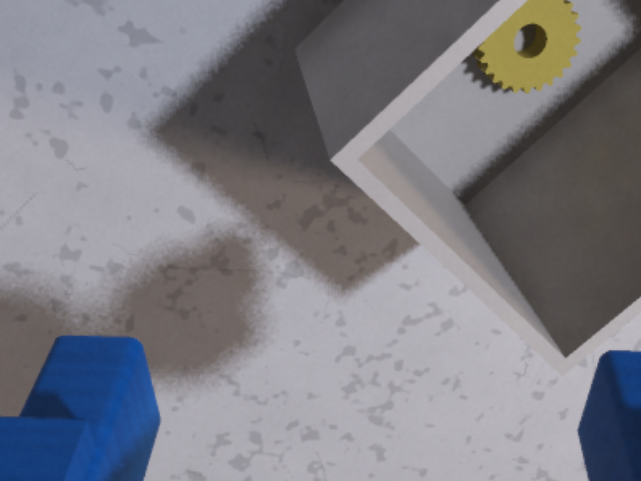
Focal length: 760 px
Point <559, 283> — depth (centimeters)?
18.8 centimeters
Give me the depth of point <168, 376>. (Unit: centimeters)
26.7 centimeters
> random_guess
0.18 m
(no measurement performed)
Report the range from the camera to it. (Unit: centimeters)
26.7 centimeters
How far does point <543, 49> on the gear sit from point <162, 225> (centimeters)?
12.6 centimeters
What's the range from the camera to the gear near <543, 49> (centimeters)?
21.5 centimeters
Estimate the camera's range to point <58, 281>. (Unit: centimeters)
24.6 centimeters
